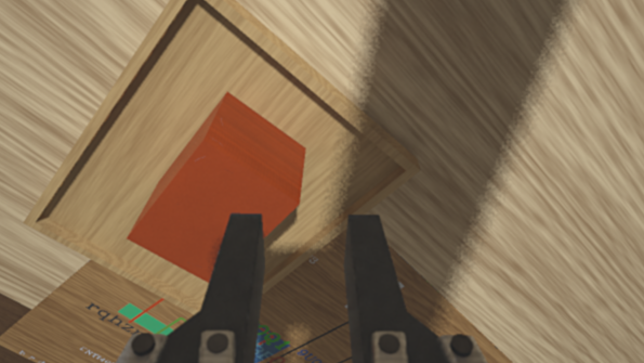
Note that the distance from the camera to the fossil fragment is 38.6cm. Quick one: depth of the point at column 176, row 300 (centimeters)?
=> It's roughly 29.5cm from the lens.
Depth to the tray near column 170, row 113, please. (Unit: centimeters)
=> Somewhere near 22.4cm.
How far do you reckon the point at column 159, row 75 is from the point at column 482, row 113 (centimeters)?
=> Looks like 15.9cm.
